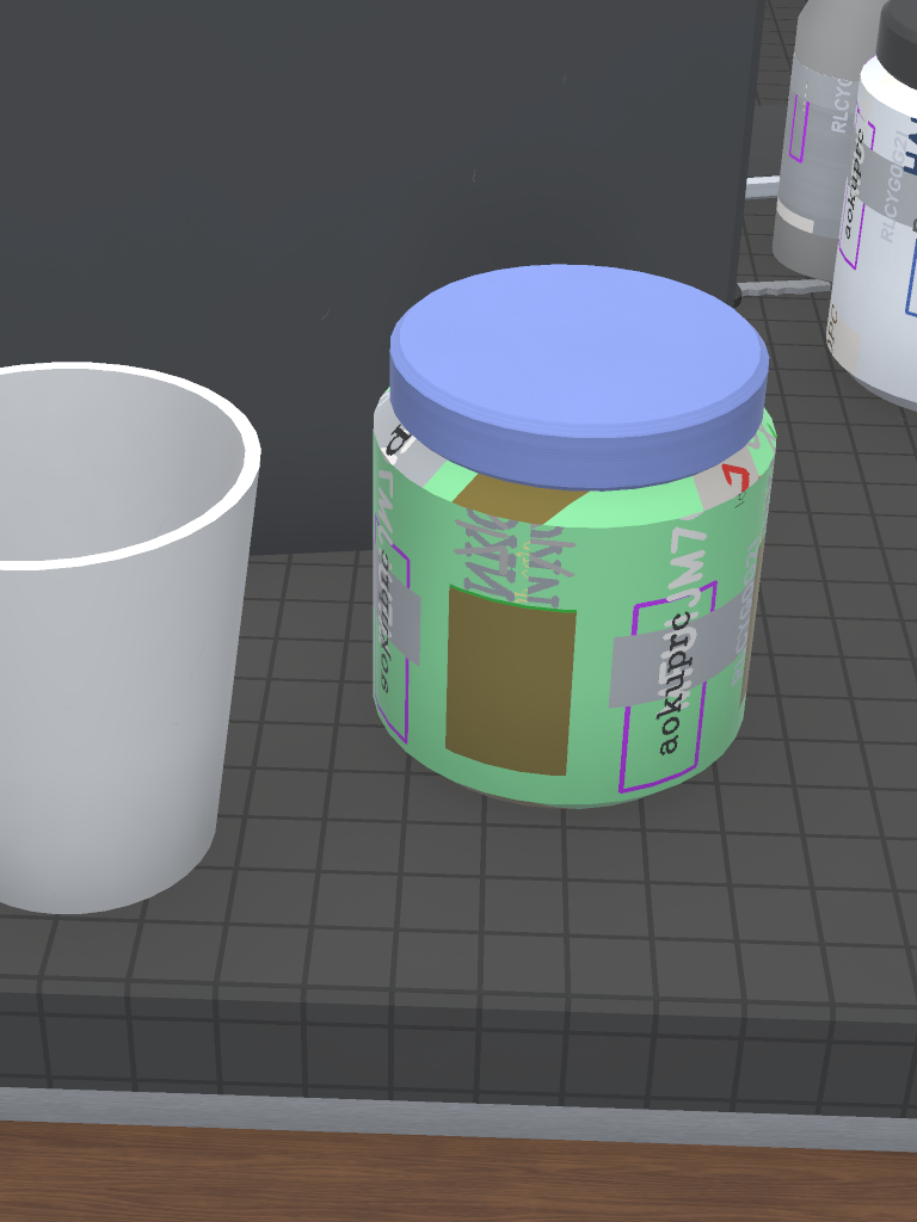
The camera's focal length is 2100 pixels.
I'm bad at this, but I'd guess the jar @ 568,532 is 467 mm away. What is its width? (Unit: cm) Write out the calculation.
Distance ≈ 44.1 cm
Edge pixels: (374, 537), (764, 537)
Span in the image = 764 − 374 = 390 px
Physical span = distance × span in the image ÷ focal length = 44.1 × 390 ÷ 2100 = 8.2 cm
